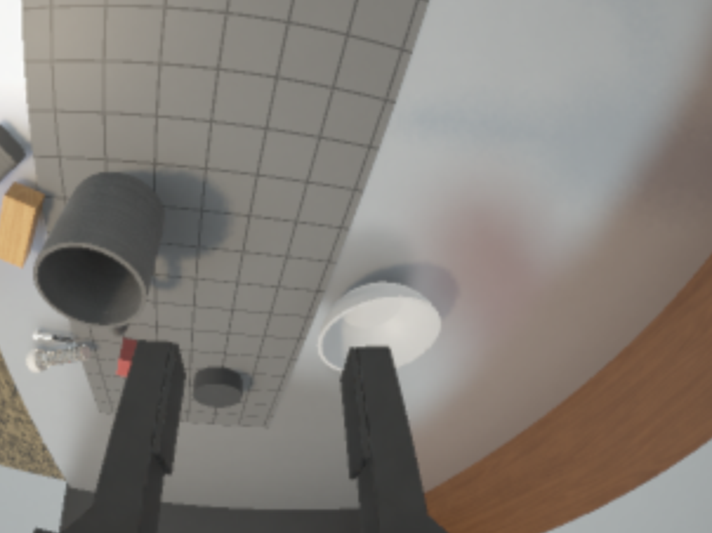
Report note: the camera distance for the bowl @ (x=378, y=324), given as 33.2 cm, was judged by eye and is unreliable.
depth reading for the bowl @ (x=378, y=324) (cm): 38.9
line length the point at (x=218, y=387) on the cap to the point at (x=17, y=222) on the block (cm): 25.7
